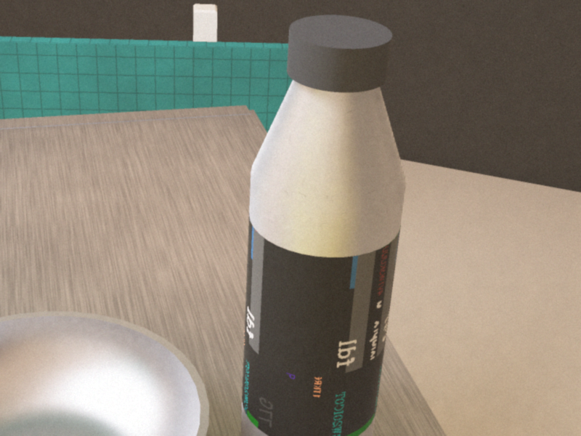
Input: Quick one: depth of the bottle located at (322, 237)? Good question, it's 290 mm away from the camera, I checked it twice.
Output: 290 mm
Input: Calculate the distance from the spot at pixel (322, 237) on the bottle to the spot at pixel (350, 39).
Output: 61 mm
